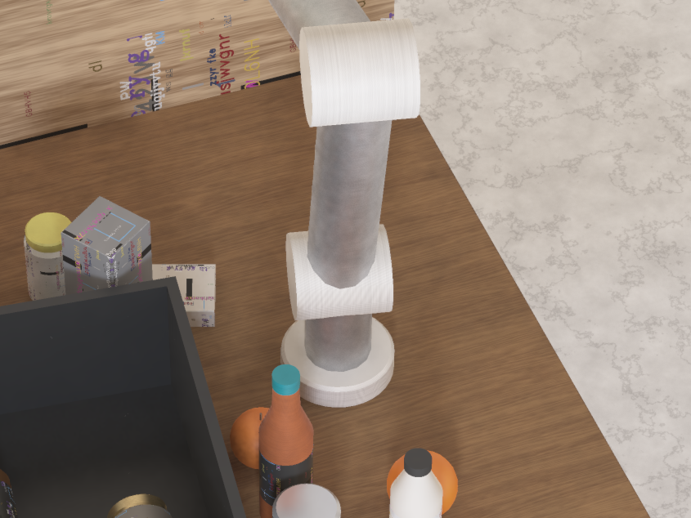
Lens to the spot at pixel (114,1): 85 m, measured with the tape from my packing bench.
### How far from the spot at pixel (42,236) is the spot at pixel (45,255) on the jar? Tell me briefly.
Roughly 0.02 m.

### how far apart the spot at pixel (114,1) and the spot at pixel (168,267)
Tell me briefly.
About 0.34 m apart.

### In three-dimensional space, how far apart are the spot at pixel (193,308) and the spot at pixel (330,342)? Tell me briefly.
Around 0.2 m, point to point.

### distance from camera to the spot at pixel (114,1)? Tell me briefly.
I think there's been a mix-up: it looks like 3.7 m, not 85 m.

